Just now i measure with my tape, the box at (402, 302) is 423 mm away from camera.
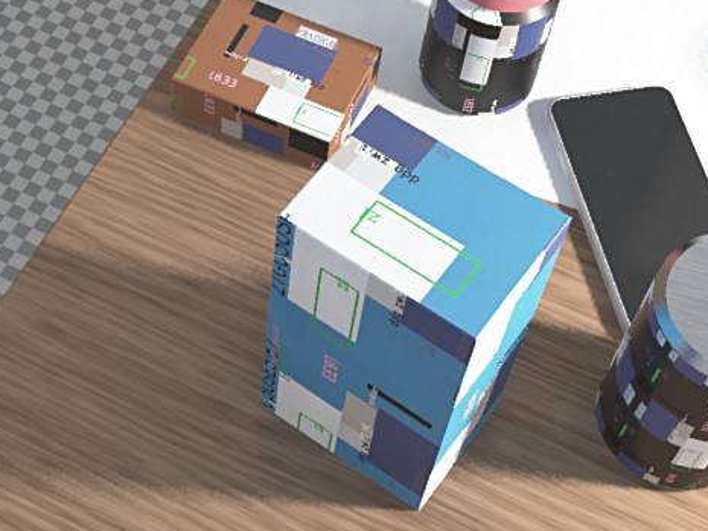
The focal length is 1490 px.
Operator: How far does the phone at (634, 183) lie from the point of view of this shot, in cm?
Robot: 59.4
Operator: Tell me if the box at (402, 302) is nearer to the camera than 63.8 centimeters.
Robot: Yep.
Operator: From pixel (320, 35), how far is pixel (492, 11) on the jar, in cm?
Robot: 7.5
